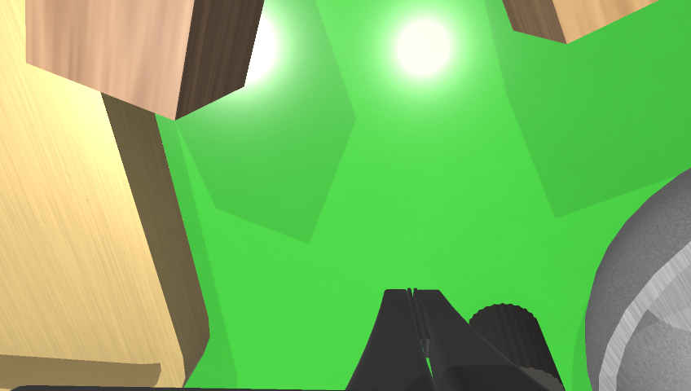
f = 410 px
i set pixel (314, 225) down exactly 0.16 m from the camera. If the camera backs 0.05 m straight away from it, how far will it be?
It works out to 0.21 m.
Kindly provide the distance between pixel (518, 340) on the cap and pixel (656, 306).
Straight line: 0.052 m.
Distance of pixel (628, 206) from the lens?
Depth: 0.139 m.
